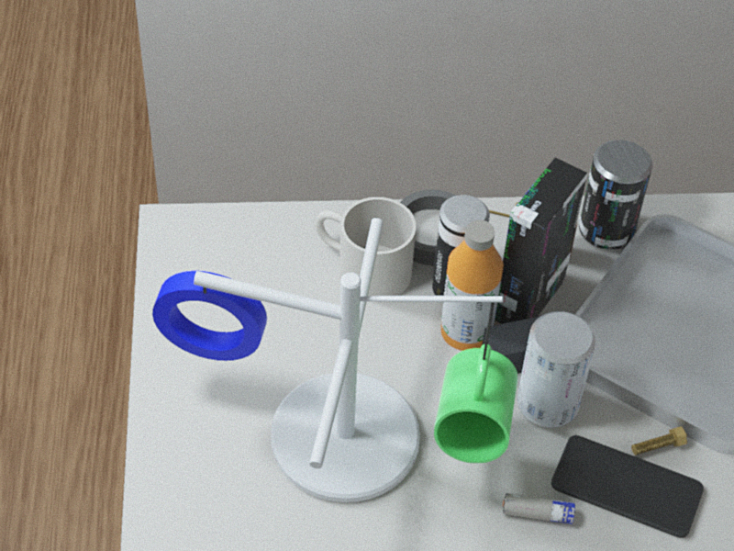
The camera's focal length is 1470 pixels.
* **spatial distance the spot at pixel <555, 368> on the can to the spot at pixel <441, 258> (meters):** 0.2
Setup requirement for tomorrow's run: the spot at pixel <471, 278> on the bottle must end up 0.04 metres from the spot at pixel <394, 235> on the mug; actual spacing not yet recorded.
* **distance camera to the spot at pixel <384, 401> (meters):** 1.55
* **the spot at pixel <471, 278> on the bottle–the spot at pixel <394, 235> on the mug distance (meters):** 0.18
